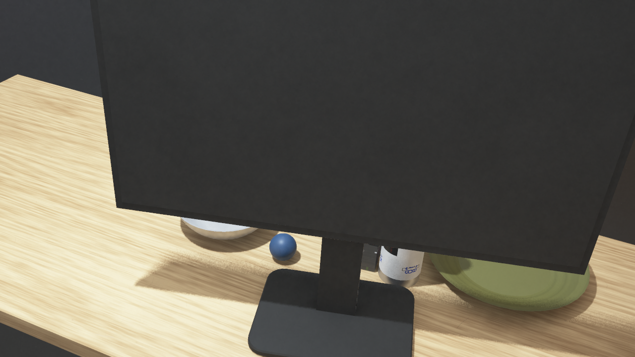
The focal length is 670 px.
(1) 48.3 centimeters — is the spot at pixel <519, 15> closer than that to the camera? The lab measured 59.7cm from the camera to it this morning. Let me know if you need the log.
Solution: no
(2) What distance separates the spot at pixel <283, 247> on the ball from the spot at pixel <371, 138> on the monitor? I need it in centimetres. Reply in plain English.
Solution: I get 27.5 centimeters.
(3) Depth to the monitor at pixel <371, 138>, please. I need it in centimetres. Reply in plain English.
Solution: 68.7 centimeters from the camera.
